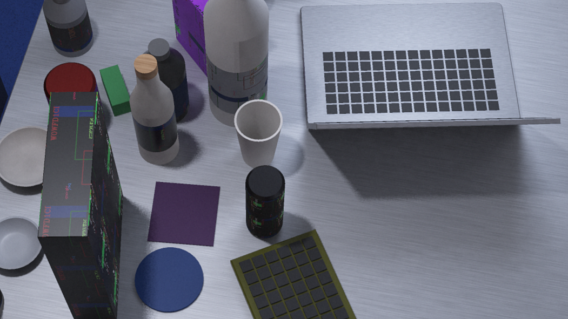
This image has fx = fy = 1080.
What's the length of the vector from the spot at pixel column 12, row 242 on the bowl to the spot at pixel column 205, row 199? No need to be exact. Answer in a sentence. From the spot at pixel column 12, row 242 on the bowl to the spot at pixel column 205, row 199 it is 28 cm.
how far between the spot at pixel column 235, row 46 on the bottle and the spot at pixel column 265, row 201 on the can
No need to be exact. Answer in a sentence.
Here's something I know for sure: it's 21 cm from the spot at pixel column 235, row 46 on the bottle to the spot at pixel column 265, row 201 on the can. The 3D distance between the spot at pixel column 235, row 46 on the bottle and the spot at pixel column 265, row 201 on the can comes to 21 cm.
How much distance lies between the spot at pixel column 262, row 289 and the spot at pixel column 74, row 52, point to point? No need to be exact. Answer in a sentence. A string stretched from the spot at pixel column 262, row 289 to the spot at pixel column 74, row 52 would measure 49 cm.
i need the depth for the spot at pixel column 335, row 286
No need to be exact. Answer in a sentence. Measured from the camera, the spot at pixel column 335, row 286 is 150 cm away.
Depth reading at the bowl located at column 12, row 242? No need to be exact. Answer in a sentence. The range from the camera to the bowl located at column 12, row 242 is 153 cm.
